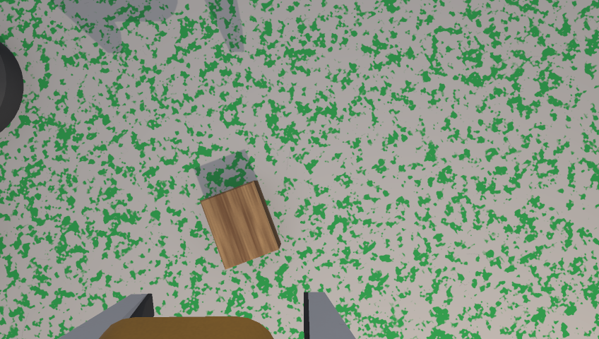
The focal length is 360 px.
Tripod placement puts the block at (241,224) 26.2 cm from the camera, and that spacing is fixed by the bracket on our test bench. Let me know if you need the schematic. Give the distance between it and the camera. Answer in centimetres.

26.2

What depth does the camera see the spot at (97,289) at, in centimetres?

28.8

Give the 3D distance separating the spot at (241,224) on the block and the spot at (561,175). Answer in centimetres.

25

